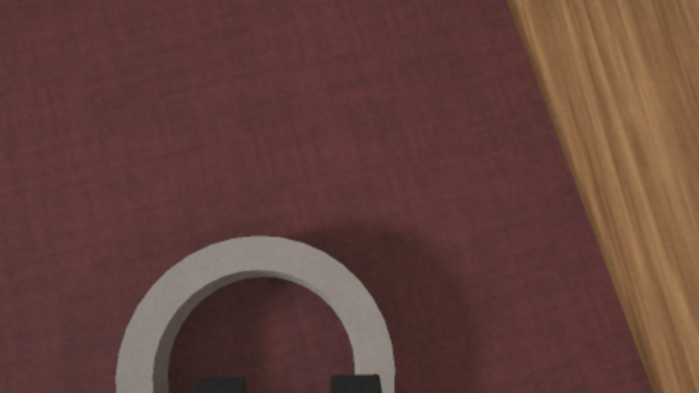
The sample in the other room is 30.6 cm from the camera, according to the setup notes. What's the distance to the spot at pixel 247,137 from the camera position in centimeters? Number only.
26.1

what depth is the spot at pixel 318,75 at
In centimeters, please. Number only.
27.1

